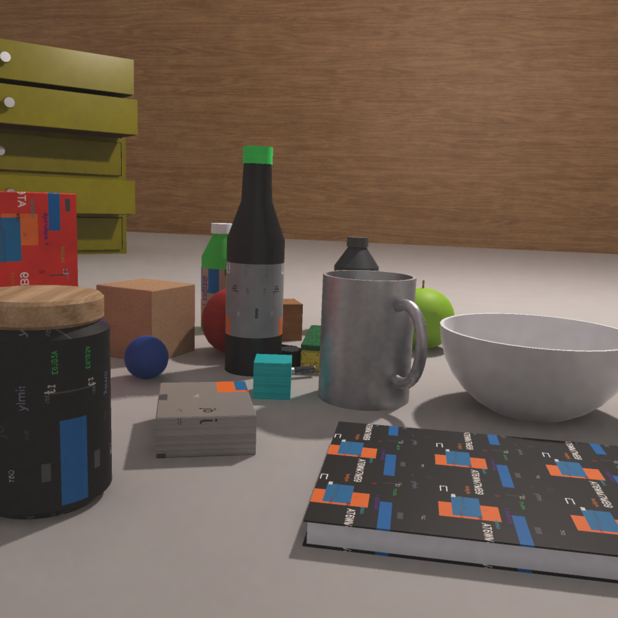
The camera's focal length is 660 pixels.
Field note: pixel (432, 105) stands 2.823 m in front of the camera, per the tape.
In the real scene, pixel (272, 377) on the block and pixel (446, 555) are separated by 0.285 m, point to point.
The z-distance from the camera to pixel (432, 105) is 2.823 m.
